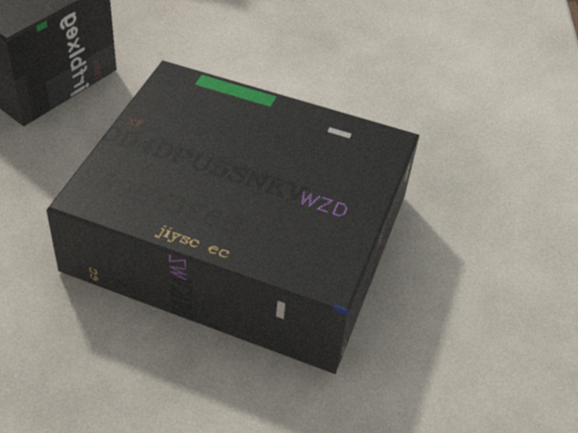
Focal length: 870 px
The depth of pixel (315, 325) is 222 mm.
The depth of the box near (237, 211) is 233 mm.
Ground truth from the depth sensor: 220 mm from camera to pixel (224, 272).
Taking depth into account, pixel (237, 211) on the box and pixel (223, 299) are 24 mm apart.
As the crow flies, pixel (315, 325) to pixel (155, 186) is 58 mm.
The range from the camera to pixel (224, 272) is 220 mm.
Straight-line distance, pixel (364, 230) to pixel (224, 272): 39 mm.
